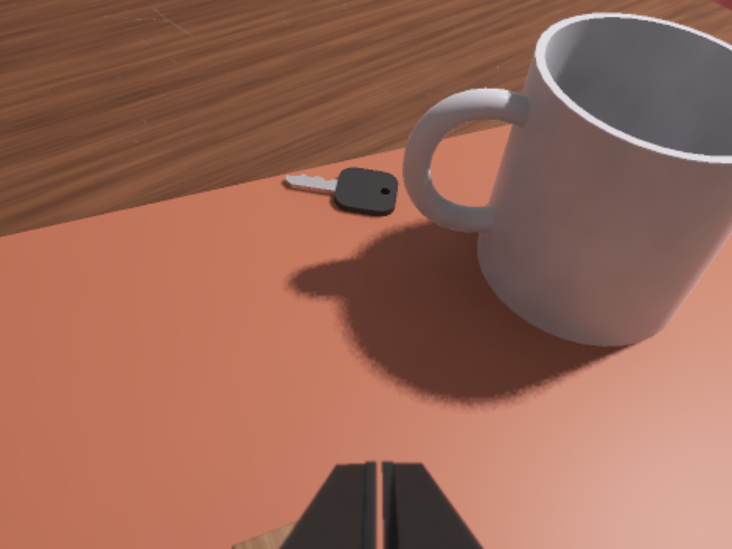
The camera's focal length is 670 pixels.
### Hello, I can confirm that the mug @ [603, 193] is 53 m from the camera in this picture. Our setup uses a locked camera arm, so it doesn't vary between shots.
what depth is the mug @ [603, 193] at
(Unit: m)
That 53 m doesn't fit this picture. I'd estimate 0.198 m.

